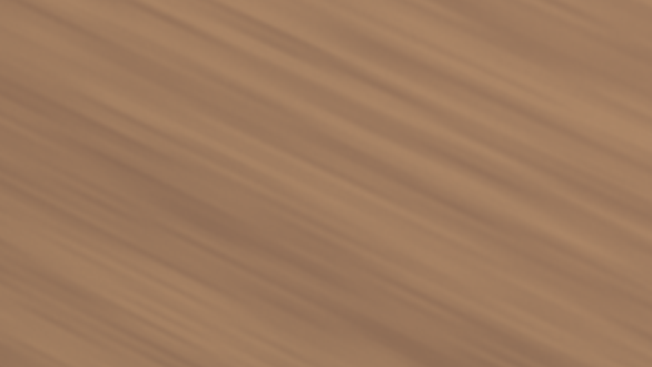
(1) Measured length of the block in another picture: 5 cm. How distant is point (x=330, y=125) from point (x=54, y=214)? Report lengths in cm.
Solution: 4.8 cm
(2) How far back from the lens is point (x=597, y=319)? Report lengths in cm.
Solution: The camera is 15.9 cm from point (x=597, y=319).
